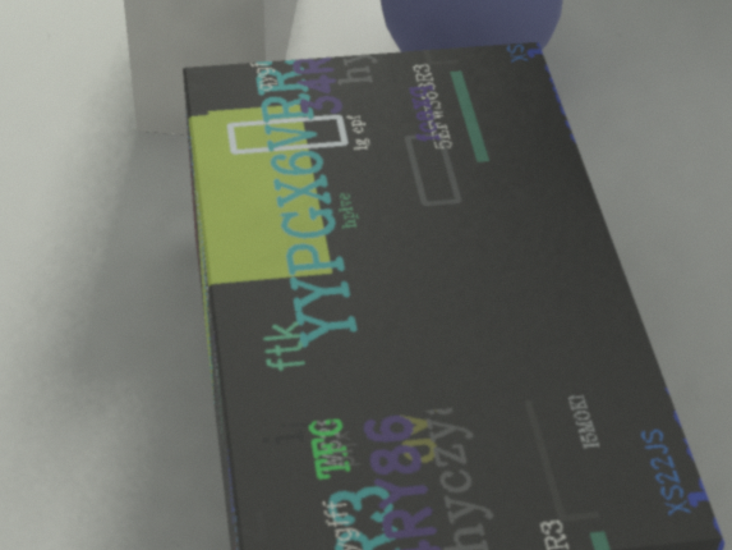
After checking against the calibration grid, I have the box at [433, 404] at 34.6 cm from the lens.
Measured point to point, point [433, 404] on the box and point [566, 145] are 9.4 cm apart.
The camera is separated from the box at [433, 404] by 34.6 cm.
